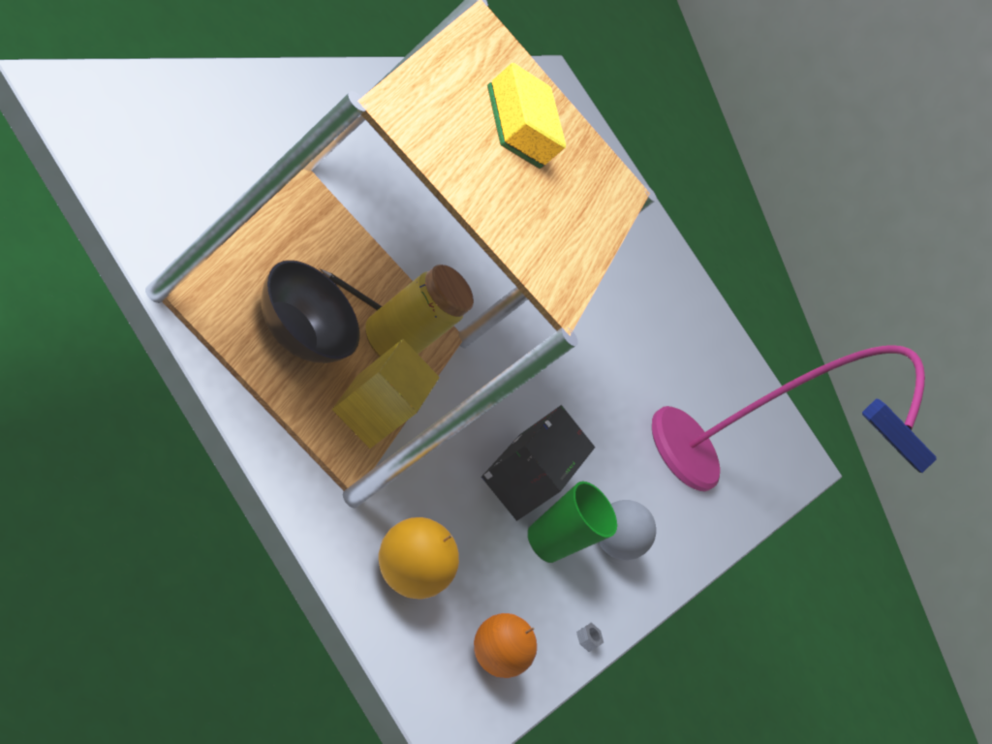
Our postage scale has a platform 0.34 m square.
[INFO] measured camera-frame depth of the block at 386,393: 1.5 m
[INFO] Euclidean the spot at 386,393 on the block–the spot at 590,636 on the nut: 0.36 m
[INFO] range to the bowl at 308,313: 1.57 m
